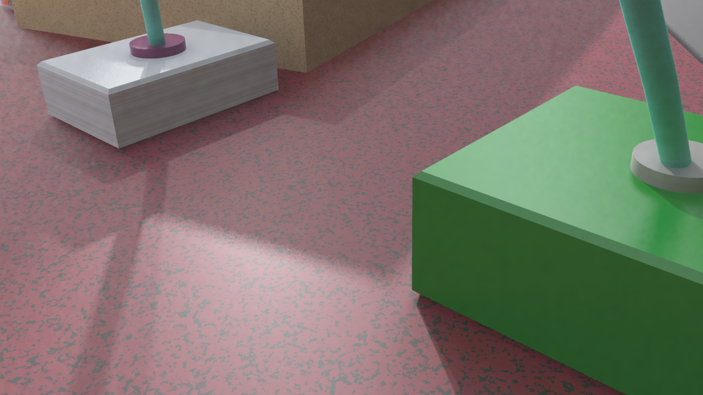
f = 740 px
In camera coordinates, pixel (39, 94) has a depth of 17.3in.
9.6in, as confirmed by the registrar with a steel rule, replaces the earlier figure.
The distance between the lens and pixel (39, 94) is 9.6in.
